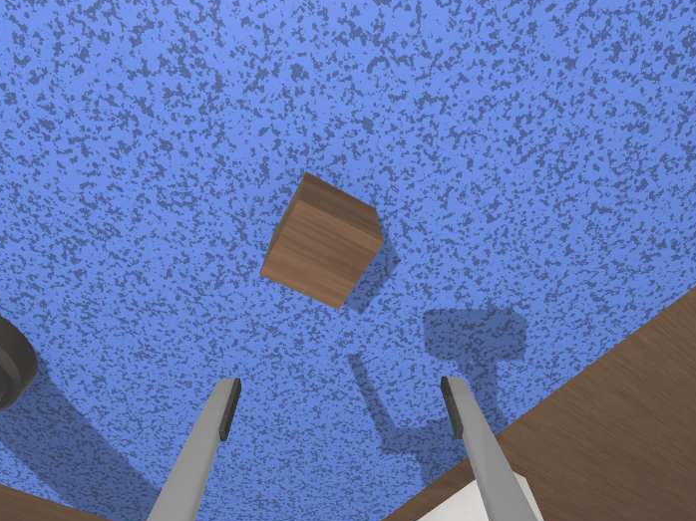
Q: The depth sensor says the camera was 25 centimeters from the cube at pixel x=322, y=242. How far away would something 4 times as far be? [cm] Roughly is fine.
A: 100 centimeters
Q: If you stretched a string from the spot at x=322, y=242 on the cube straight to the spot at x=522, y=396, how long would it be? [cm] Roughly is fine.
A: 29 centimeters
